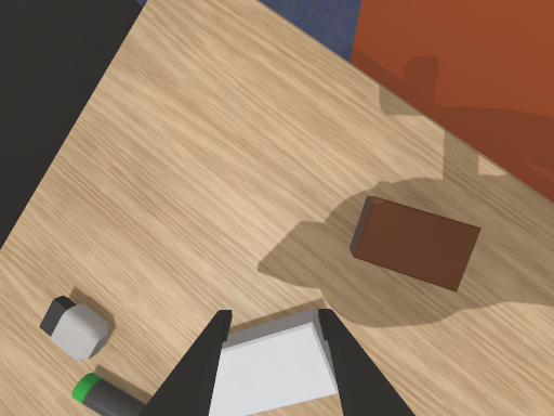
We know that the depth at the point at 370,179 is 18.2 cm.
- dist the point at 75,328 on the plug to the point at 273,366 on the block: 16.3 cm.
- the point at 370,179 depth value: 18.2 cm.
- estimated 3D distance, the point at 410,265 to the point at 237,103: 16.2 cm.
